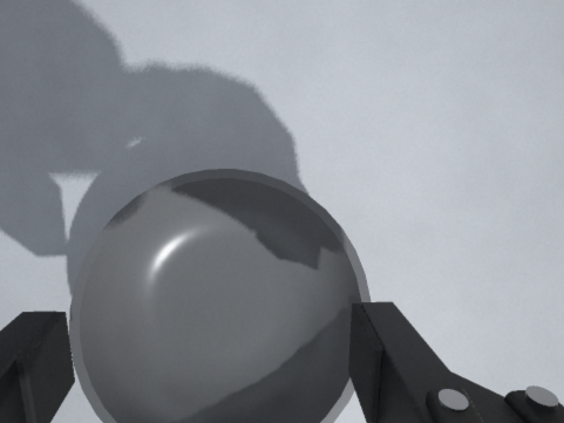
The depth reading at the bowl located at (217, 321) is 14 centimetres.
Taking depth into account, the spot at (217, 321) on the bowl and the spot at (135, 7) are 12.1 centimetres apart.
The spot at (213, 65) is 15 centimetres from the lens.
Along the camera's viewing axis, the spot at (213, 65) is 15 centimetres out.
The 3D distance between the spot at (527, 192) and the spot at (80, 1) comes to 19 centimetres.
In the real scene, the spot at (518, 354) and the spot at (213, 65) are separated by 16.1 centimetres, point to point.
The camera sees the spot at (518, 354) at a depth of 15.7 centimetres.
